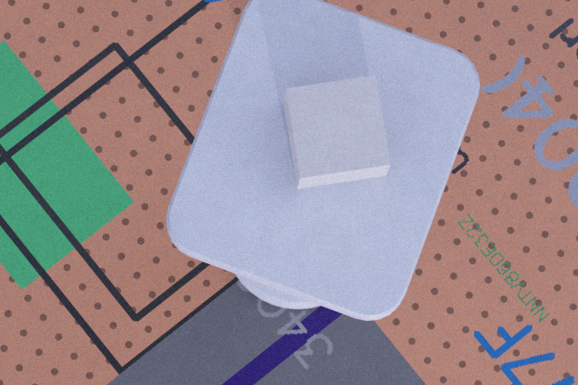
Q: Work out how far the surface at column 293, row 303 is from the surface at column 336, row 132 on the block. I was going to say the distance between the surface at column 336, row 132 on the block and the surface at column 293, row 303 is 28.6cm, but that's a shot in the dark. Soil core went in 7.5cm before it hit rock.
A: Approximately 21cm.
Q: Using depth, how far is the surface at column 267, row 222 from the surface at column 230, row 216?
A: approx 1.2cm
